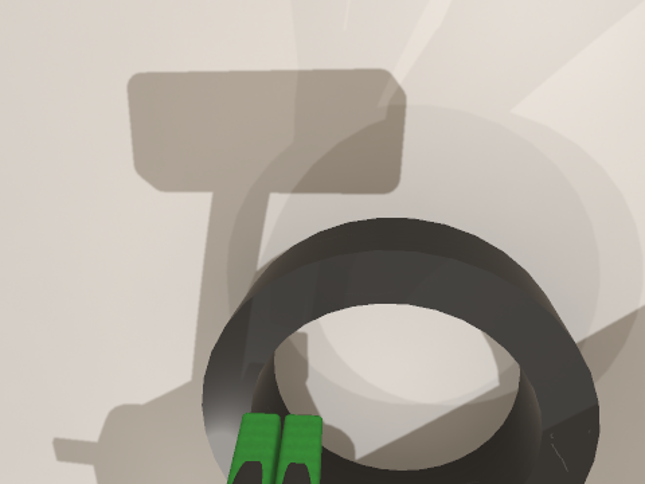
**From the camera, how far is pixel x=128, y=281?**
approximately 15.1cm

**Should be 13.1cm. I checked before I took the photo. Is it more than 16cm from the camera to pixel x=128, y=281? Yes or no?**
no

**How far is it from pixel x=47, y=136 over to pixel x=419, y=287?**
approximately 9.8cm

